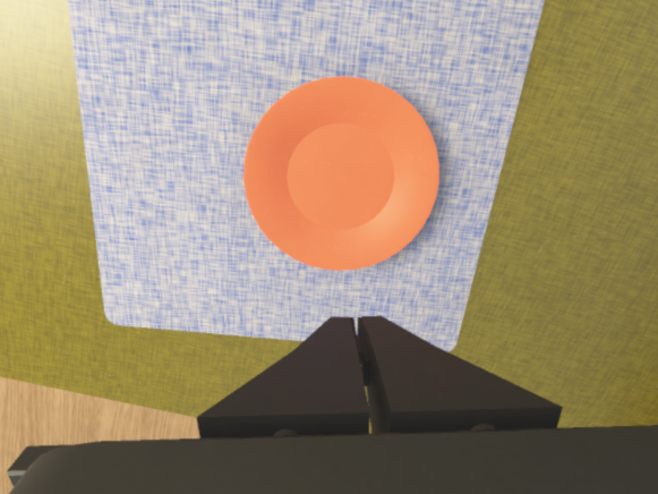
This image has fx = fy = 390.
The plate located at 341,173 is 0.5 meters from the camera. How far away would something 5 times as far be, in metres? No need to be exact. 2.5 meters
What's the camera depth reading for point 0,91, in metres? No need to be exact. 0.47 meters
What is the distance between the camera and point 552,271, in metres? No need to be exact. 0.56 meters
